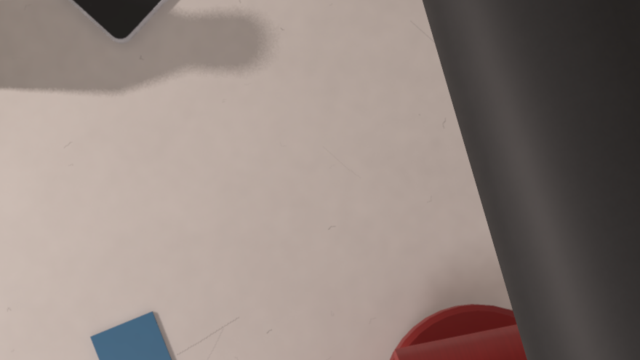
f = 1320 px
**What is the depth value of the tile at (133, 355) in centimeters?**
About 90.6 centimeters

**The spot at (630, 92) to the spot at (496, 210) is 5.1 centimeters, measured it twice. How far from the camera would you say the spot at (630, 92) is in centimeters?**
About 36.4 centimeters

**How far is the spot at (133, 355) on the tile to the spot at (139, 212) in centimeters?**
About 9.8 centimeters

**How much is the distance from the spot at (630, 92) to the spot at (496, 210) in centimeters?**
5.1 centimeters

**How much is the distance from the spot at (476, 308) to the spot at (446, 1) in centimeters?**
About 50.1 centimeters

